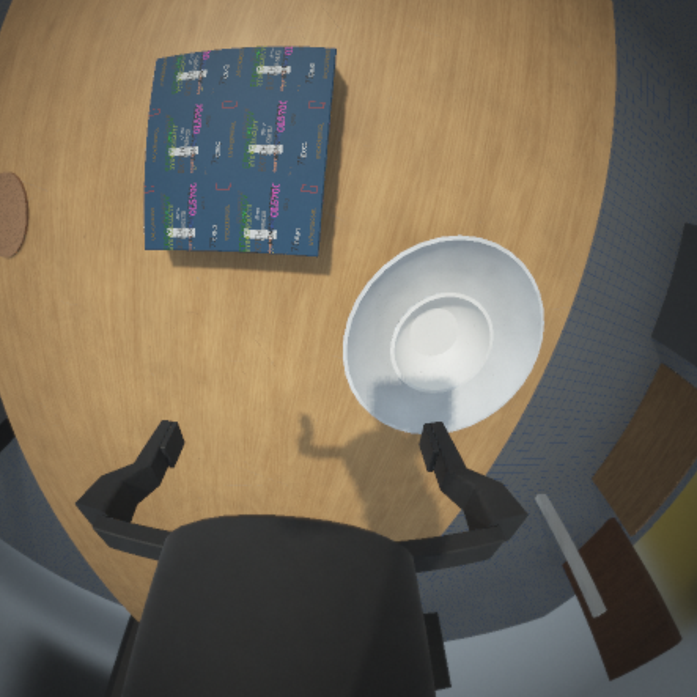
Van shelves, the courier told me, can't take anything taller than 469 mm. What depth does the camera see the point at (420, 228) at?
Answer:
240 mm
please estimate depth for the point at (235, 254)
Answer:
239 mm
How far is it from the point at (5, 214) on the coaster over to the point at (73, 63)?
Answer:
176 mm
